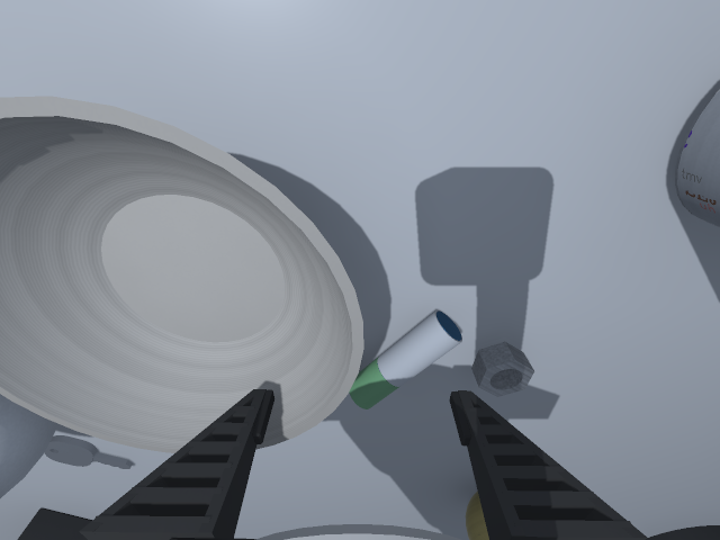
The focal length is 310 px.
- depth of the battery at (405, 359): 11.5 cm.
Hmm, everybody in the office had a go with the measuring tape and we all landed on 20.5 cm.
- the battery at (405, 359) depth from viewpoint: 20.5 cm.
